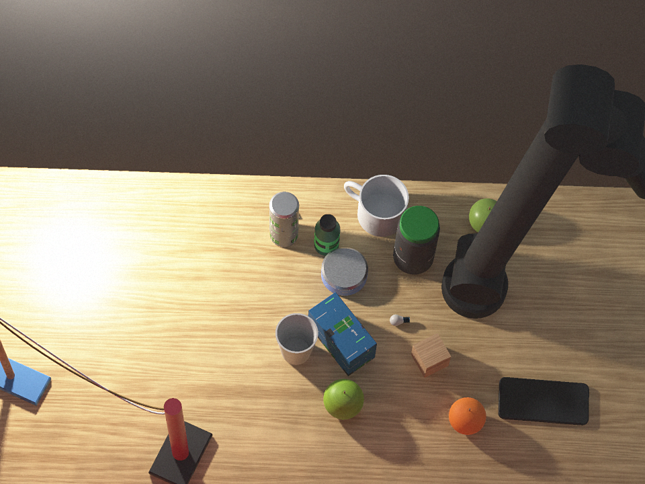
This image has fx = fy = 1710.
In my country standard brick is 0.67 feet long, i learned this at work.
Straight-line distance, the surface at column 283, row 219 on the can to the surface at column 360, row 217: 0.6 feet.
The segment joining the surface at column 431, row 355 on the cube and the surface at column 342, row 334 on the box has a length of 0.5 feet.
